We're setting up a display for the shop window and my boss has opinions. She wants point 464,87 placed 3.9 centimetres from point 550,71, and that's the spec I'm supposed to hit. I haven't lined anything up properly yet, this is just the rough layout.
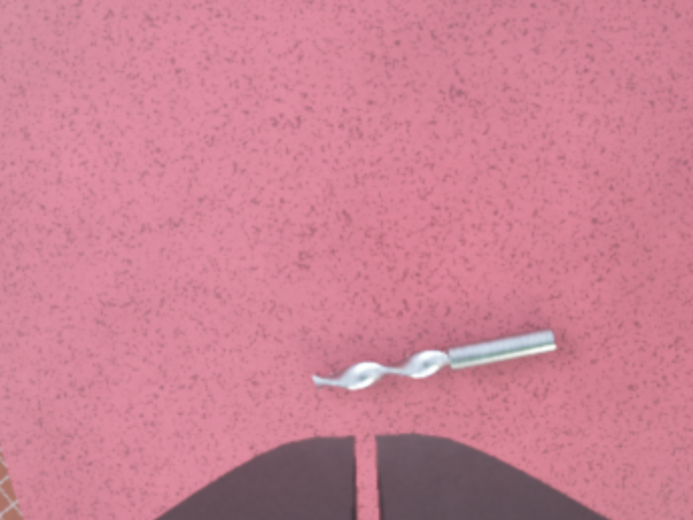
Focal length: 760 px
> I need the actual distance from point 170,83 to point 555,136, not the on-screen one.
Approximately 10.8 centimetres.
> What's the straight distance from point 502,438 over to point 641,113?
That's roughly 10.2 centimetres.
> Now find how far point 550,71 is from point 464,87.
~2.5 centimetres
